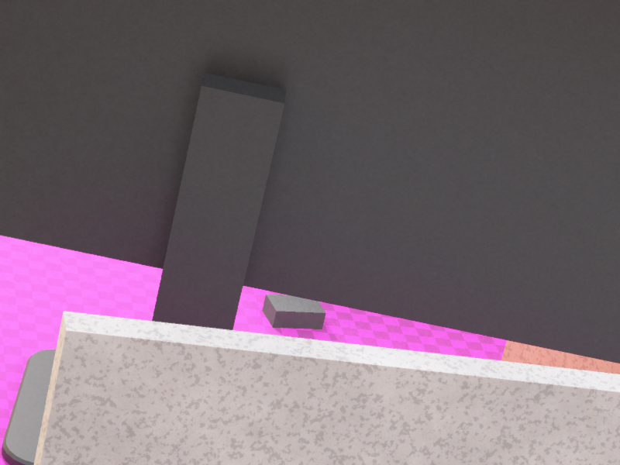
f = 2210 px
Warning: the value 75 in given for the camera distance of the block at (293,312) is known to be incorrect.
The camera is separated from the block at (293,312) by 69 in.
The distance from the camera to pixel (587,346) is 60 in.
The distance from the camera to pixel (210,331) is 44 in.
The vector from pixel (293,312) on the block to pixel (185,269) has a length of 12 in.
